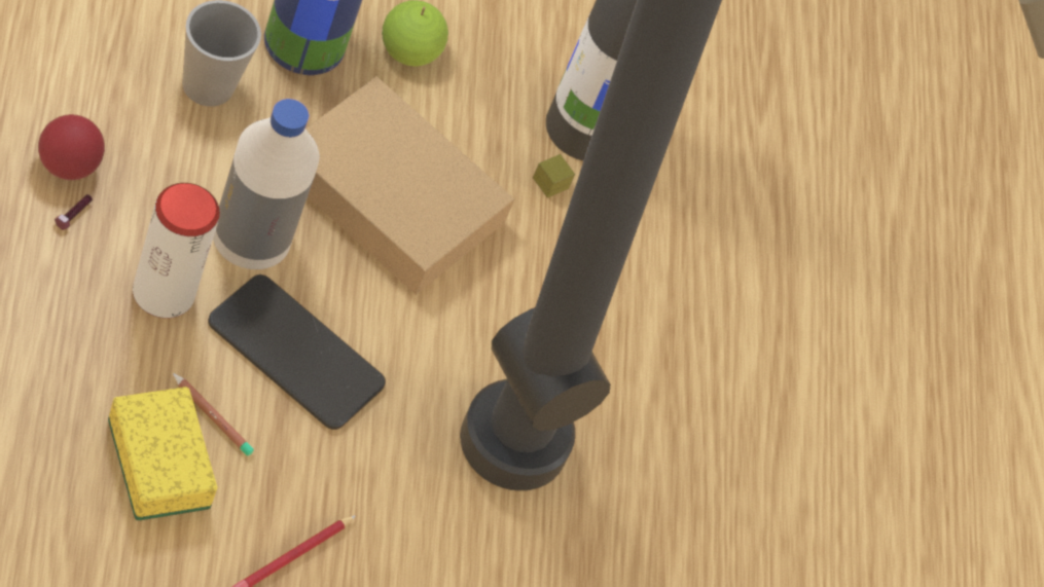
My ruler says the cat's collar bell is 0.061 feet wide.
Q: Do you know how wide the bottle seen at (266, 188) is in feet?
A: It's about 0.2 feet across.
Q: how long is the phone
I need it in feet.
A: About 0.5 feet.
